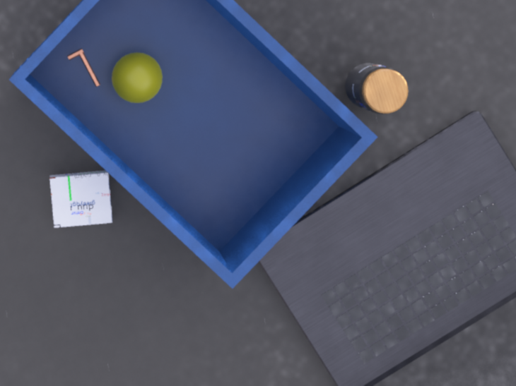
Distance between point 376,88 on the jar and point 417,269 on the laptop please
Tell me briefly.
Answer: Somewhere around 0.29 metres.
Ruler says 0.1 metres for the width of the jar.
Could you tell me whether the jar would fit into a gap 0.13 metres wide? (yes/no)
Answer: Yes.
